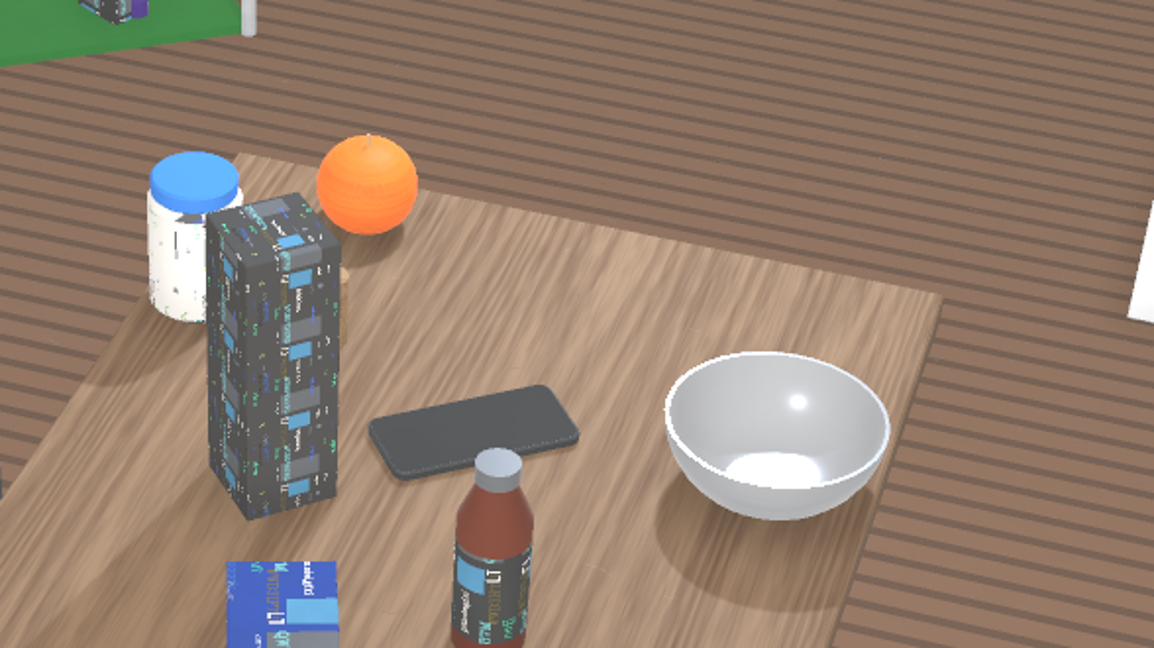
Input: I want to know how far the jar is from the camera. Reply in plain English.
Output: The jar sits about 225 cm away.
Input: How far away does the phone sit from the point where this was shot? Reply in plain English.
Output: I'd say 221 cm.
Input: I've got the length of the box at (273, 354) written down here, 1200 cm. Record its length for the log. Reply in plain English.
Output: 1200 cm can't be right. It looks like about 23 cm.
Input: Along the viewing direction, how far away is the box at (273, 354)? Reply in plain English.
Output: Around 205 cm.
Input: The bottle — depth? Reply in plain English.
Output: 197 cm or so.
